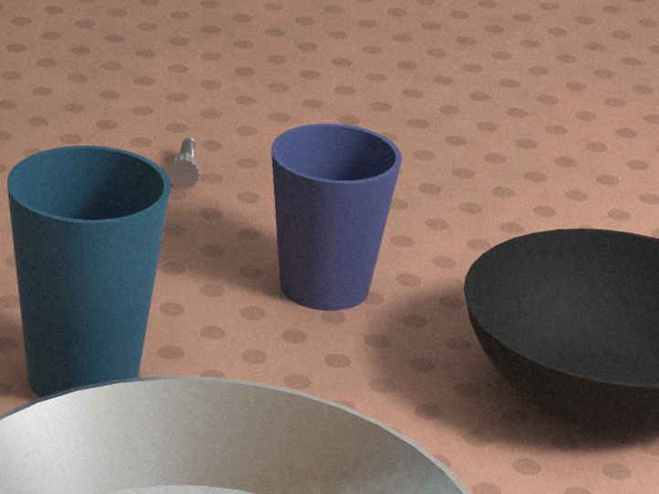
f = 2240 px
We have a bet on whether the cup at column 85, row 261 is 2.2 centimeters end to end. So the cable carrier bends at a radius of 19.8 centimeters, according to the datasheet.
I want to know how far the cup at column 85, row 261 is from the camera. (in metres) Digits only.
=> 1.019
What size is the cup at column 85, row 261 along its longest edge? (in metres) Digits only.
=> 0.112
